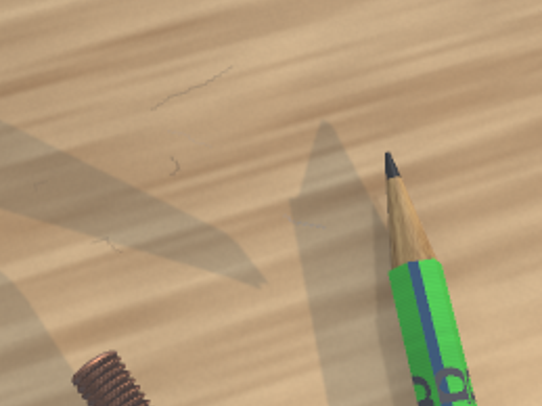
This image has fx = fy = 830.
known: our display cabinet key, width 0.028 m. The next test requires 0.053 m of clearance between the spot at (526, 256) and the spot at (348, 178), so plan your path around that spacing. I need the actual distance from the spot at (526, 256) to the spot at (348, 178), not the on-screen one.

My estimate is 0.032 m.

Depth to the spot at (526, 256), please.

Its depth is about 0.142 m.

